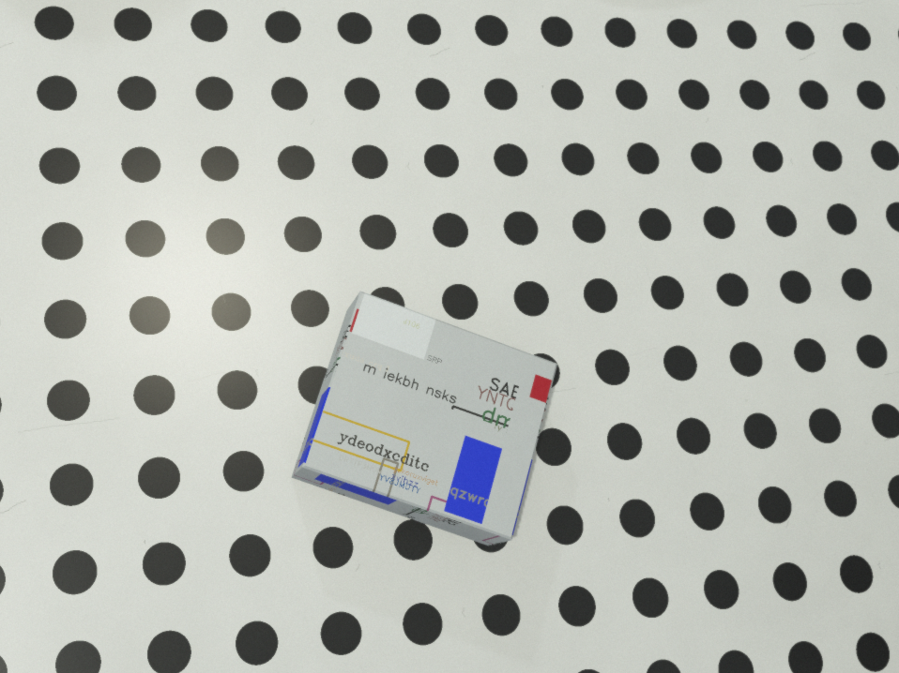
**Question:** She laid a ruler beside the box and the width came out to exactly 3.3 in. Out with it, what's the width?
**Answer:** It's 3.3 in, as stated.

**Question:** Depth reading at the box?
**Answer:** It's 16.5 in away.

